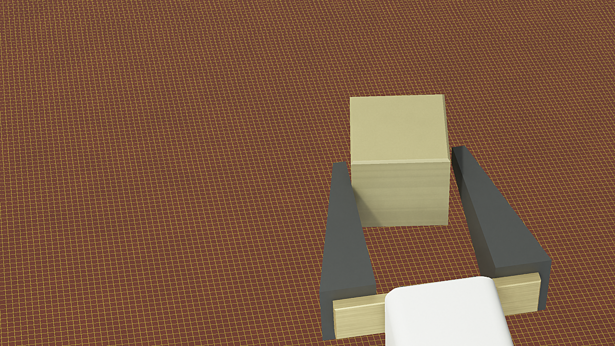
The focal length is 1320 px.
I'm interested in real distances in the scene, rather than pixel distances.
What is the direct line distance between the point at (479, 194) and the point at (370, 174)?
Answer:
55 millimeters.
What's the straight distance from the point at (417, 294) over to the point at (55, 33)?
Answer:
1862 millimeters.
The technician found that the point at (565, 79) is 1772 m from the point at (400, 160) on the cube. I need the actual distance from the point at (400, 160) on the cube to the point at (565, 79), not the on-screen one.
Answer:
1772 m can't be right. It looks like about 1772 millimeters.
